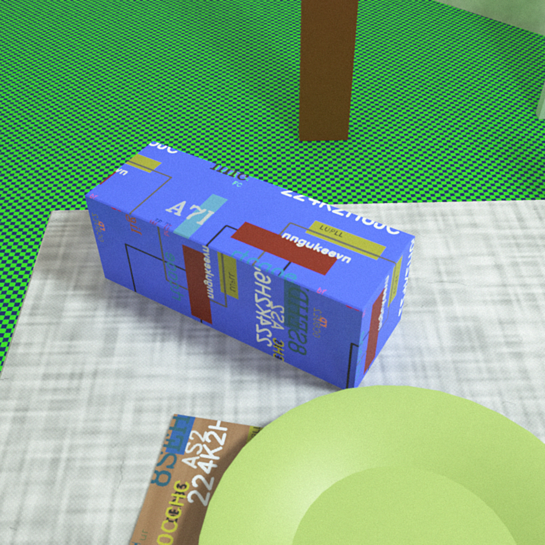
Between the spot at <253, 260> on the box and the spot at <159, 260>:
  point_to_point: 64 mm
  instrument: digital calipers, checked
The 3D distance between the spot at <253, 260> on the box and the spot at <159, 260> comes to 64 mm.
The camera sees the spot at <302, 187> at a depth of 1790 mm.
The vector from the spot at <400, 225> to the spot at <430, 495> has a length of 189 mm.
